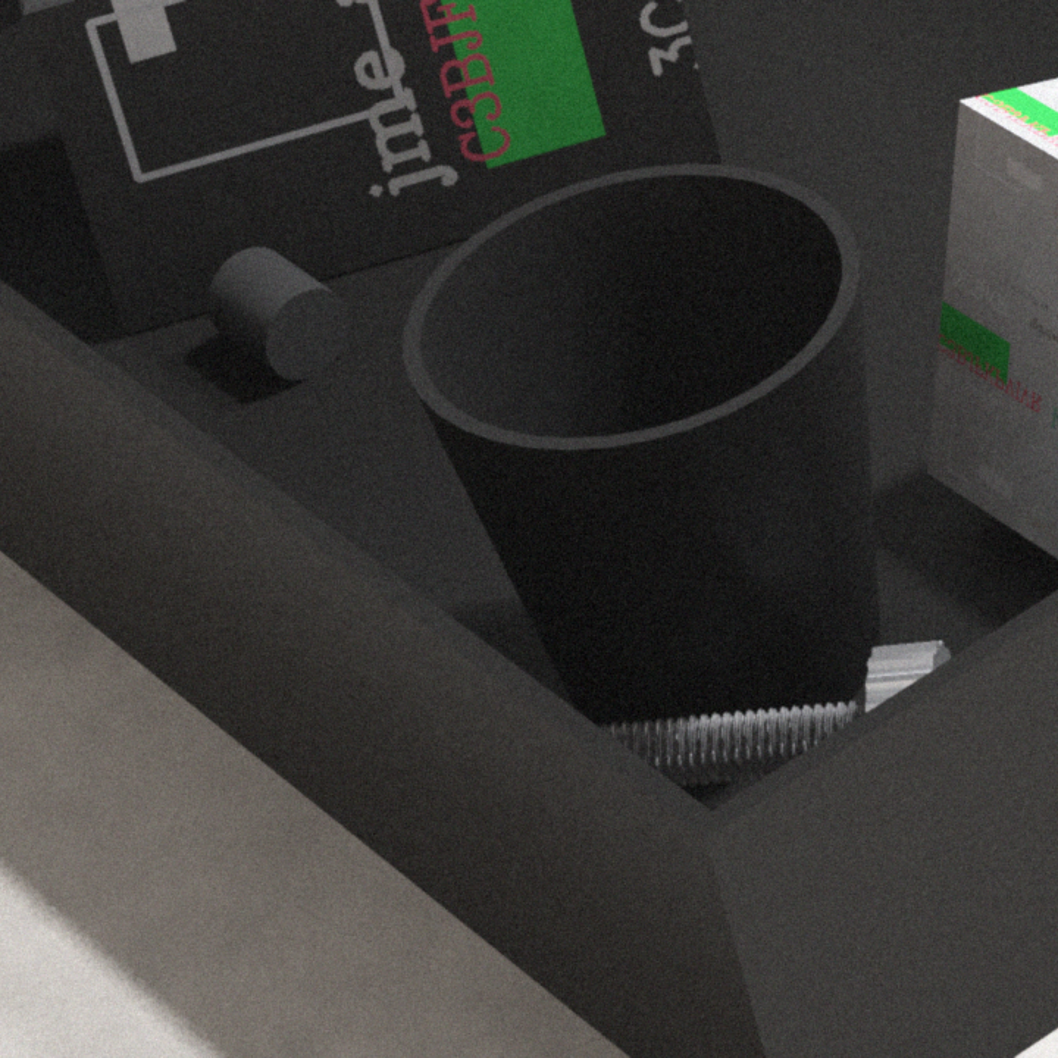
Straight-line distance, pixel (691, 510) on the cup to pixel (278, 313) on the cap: 16.7 cm.
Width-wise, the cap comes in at 1.8 cm.
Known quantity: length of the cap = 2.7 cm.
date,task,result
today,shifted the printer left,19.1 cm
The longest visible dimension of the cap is 2.7 cm.
